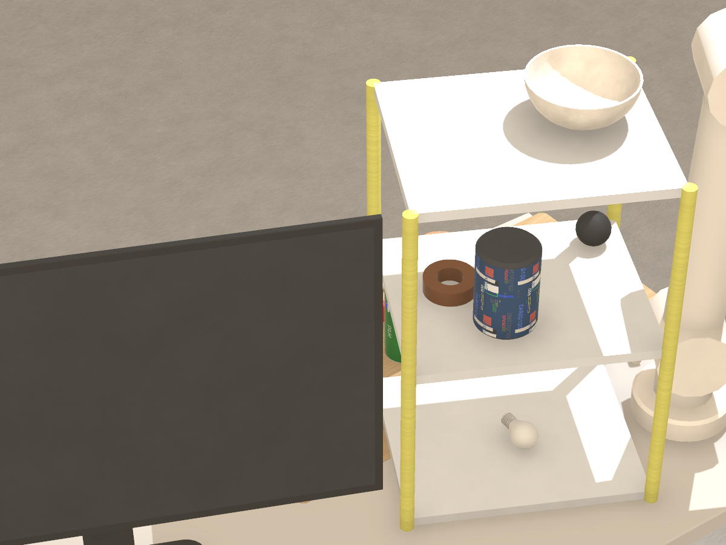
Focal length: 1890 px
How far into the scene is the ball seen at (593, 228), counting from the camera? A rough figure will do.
About 2.2 meters
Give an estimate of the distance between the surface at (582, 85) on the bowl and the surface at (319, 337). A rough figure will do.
About 0.4 meters
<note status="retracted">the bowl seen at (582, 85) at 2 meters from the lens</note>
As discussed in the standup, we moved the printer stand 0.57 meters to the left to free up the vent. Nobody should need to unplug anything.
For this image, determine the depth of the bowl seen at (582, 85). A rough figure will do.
About 2.1 meters
